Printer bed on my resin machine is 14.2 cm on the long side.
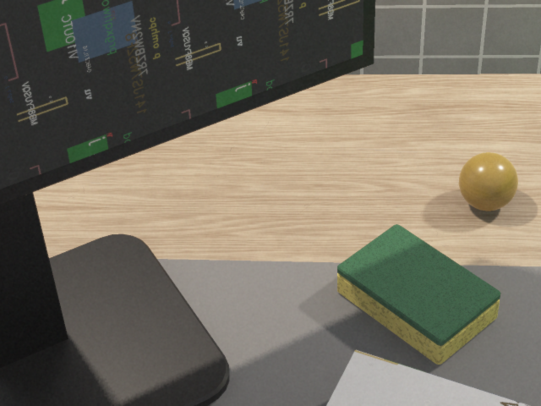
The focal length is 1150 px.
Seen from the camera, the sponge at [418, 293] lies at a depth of 75.5 cm.
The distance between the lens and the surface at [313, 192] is 87.1 cm.
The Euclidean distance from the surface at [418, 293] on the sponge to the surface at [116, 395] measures 20.6 cm.
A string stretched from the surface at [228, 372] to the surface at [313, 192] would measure 18.9 cm.
